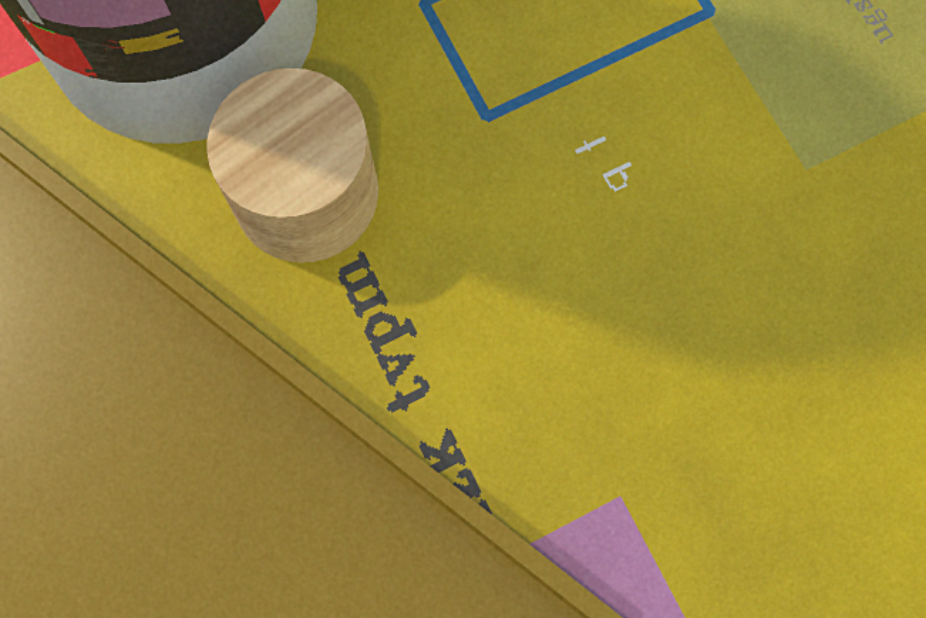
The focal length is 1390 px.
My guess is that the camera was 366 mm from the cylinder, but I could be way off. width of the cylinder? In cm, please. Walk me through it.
Depth ≈ 33.0 cm
Opposite edges: (226, 199), (366, 129)
Apparent size = √((366 − 226)² + (199 − 129)²) = 157 px
Real size = depth × apparent size / focal length = 33.0 × 157 / 1390 = 3.7 cm
